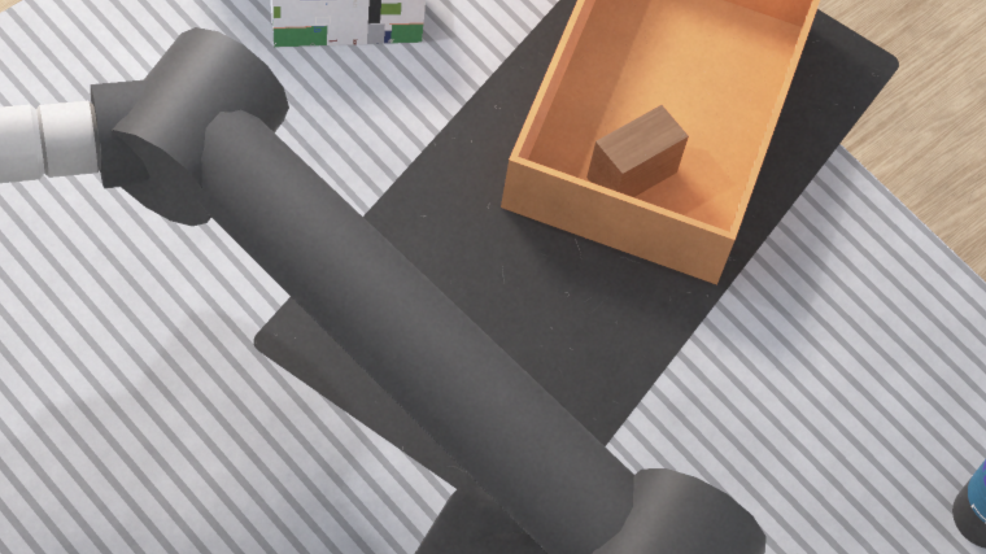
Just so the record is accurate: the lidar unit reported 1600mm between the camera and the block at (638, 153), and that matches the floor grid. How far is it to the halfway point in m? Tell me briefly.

Going by the figure you gave, it's 0.8 metres.

